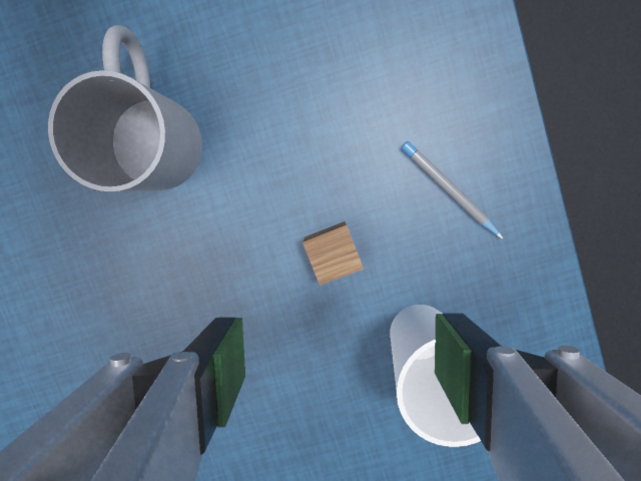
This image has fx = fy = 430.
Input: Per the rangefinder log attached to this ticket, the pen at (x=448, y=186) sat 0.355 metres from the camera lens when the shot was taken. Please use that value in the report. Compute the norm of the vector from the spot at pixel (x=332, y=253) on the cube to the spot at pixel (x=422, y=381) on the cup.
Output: The Euclidean distance from the spot at pixel (x=332, y=253) on the cube to the spot at pixel (x=422, y=381) on the cup measures 0.126 metres.
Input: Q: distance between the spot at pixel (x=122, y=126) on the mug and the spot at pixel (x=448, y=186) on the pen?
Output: Between the spot at pixel (x=122, y=126) on the mug and the spot at pixel (x=448, y=186) on the pen, the distance is 0.276 metres.
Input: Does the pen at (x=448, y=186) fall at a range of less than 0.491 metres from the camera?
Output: Yes
